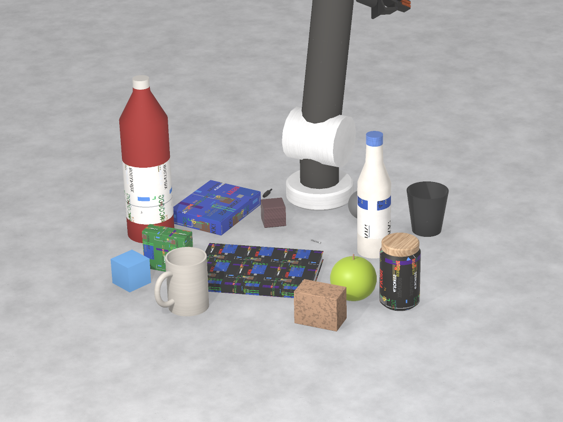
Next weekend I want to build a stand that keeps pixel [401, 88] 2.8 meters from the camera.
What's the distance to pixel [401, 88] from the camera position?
Approximately 3.4 meters.
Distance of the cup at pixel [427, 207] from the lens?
It's 2.8 meters away.
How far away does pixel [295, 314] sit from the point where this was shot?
Estimated at 2.5 meters.
